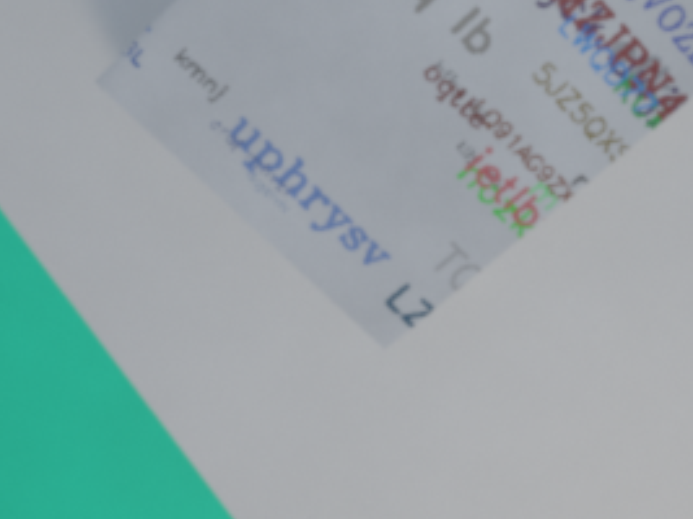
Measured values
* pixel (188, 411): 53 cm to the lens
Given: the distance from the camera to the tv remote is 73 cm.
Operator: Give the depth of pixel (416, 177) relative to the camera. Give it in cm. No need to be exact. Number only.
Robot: 44
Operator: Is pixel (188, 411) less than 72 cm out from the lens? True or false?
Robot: true
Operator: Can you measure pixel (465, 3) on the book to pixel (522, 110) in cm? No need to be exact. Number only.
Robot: 4
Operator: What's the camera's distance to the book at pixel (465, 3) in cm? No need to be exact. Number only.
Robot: 41
